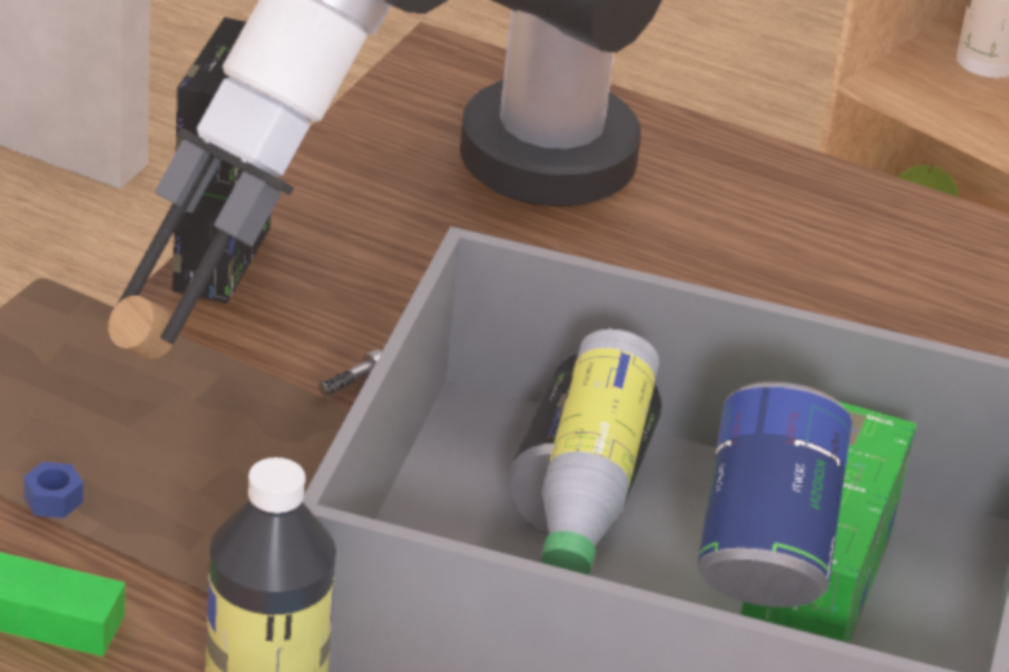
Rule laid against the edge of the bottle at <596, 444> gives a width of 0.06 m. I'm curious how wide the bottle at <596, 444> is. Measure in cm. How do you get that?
Actual size = 6.0 cm (as stated)
No estimate is needed, so the answer is 6.0 cm.
